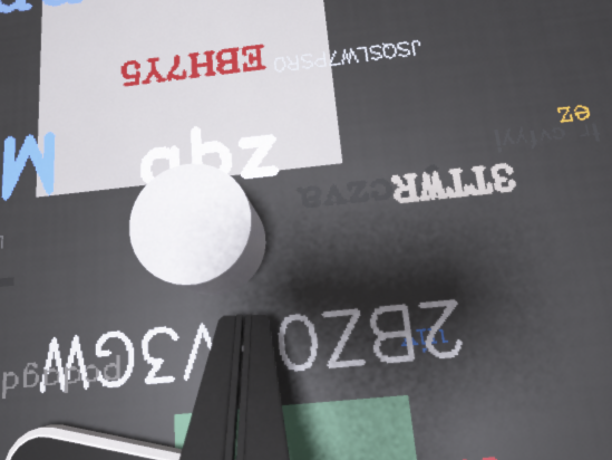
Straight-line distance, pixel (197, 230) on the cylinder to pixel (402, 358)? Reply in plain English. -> I'd say 63 millimeters.
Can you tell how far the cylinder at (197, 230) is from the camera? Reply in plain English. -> Roughly 127 millimeters.
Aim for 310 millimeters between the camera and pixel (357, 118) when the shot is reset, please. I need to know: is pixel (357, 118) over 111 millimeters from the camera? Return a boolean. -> True
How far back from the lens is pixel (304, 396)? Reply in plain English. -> About 144 millimeters from the camera.
